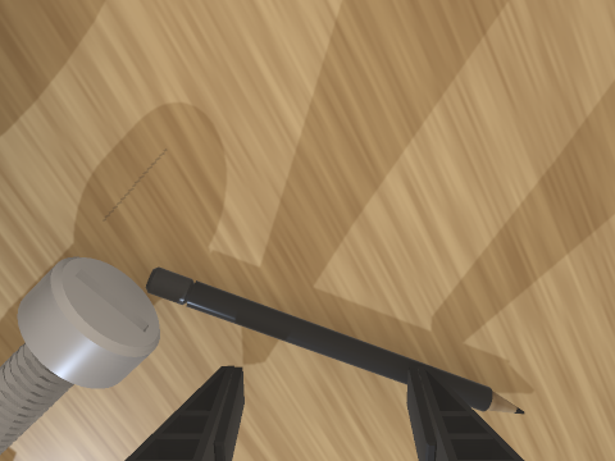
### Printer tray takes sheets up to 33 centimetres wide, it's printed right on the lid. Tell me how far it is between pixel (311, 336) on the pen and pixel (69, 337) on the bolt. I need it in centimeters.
5.9 centimetres

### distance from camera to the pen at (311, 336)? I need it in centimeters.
15.3 centimetres

